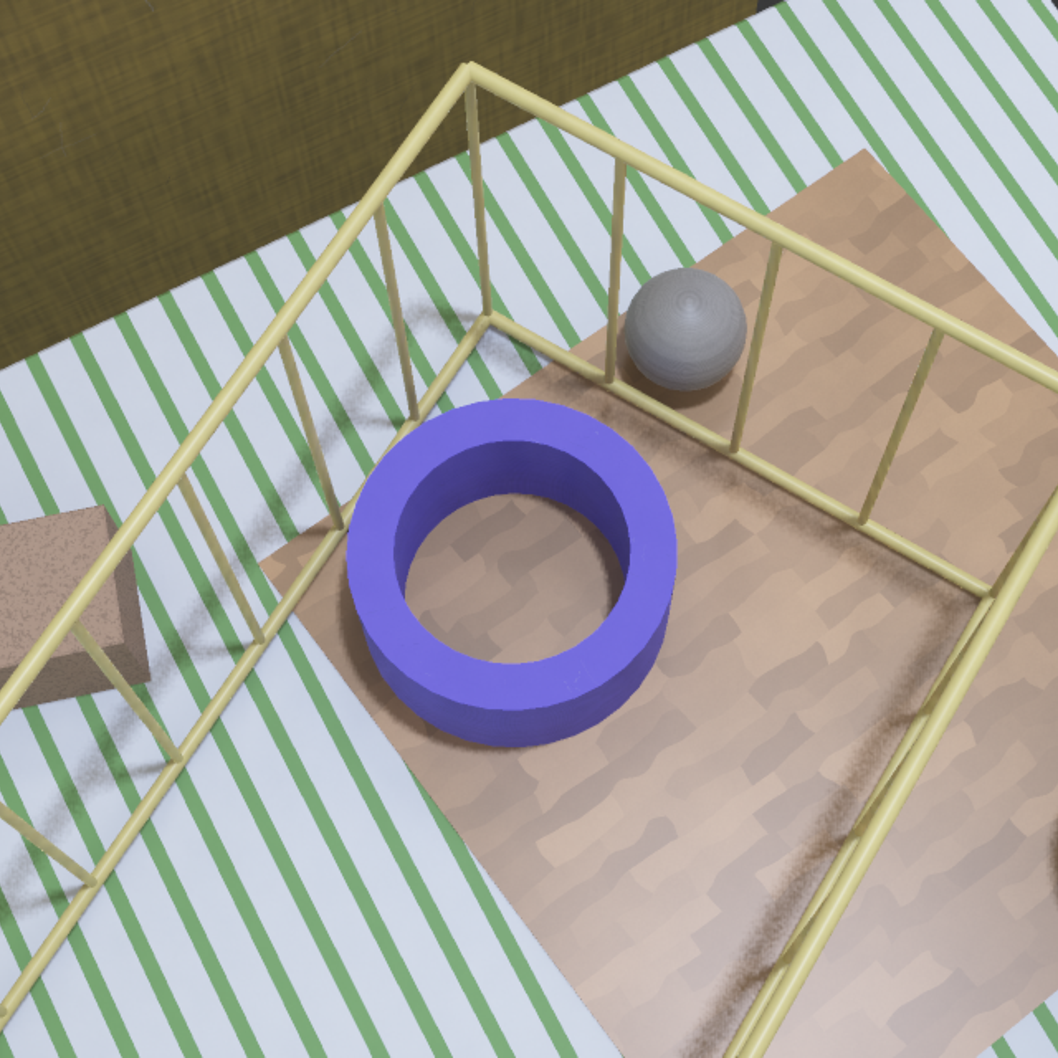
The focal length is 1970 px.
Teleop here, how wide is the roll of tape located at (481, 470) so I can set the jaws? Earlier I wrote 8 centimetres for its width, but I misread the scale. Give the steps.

Distance: about 62.9 cm
Endpoints: (359, 618), (673, 524)
Span in pixels = sqrt((673 - 359)^2 + (618 - 524)^2) = 328 px
Real span = distance * span in pixels / focal length = 62.9 * 328 / 1970 = 10.5 cm
